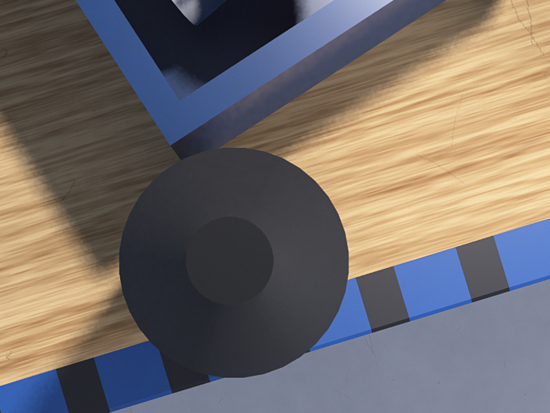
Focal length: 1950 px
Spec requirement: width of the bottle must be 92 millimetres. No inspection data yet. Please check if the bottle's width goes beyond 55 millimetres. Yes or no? yes
